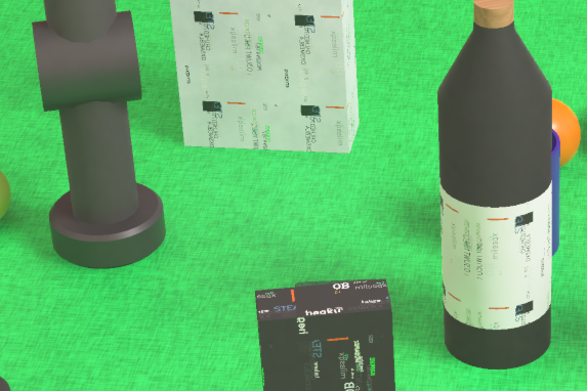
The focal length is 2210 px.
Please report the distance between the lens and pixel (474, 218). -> Roughly 1.71 m
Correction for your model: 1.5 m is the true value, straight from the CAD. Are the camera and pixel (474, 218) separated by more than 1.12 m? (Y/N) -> Y
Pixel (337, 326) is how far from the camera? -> Roughly 1.39 m
